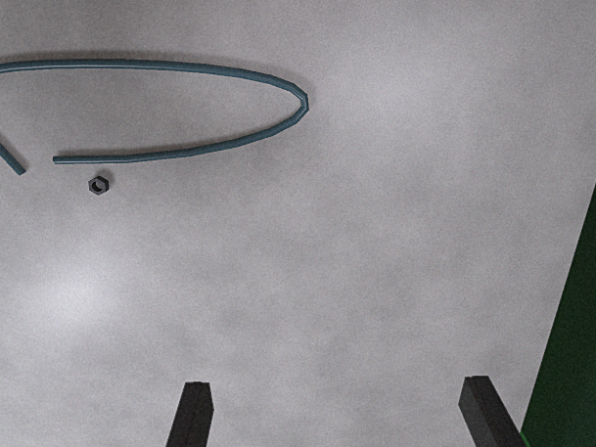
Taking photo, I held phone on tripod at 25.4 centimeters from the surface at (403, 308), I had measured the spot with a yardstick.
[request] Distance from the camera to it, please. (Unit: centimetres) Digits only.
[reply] 25.4
